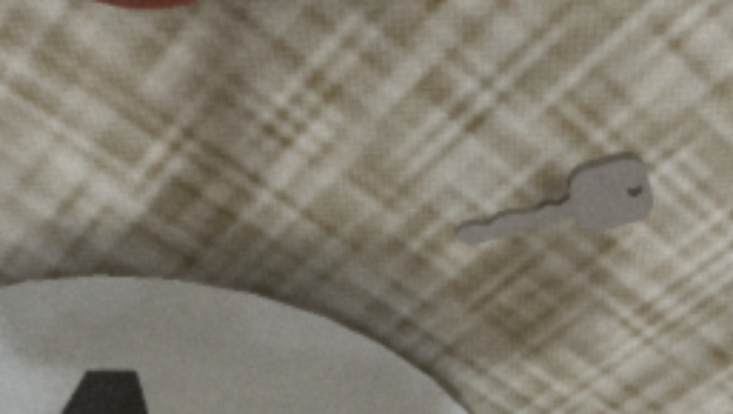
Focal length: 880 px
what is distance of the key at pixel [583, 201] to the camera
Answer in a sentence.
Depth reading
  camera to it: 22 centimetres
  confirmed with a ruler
I'll go with the given 22 centimetres.

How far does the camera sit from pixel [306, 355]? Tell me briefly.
24.4 centimetres from the camera.

